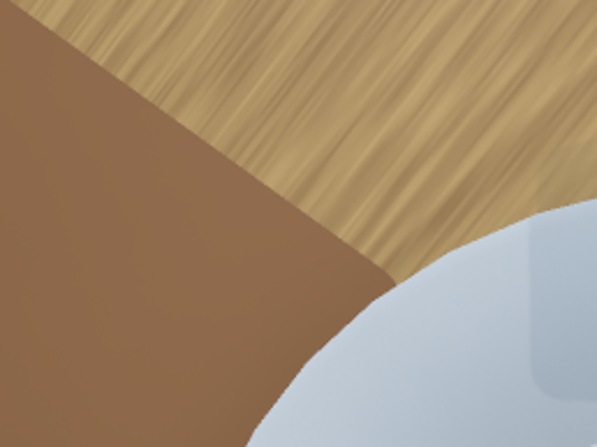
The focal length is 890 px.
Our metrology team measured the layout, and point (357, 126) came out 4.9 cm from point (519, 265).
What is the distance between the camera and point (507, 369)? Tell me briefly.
15.8 cm.

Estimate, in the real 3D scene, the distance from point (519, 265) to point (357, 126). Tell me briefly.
Based on your figure, 4.9 cm.

